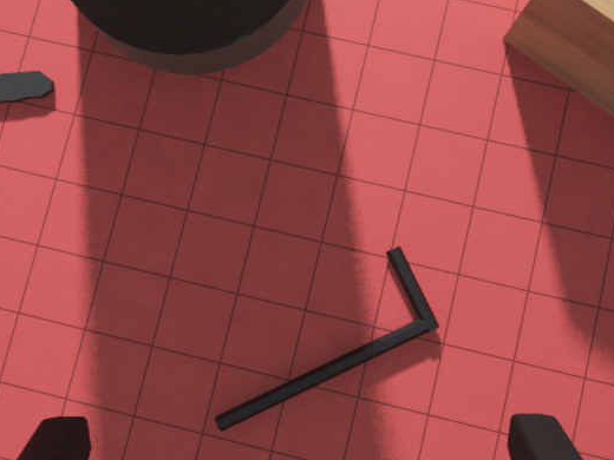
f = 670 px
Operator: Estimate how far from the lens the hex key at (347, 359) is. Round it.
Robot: about 0.16 m
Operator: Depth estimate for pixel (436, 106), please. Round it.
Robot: about 0.17 m
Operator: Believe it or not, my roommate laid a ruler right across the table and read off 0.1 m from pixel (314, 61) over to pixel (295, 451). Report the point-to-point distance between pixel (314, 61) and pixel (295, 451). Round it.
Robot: 0.1 m
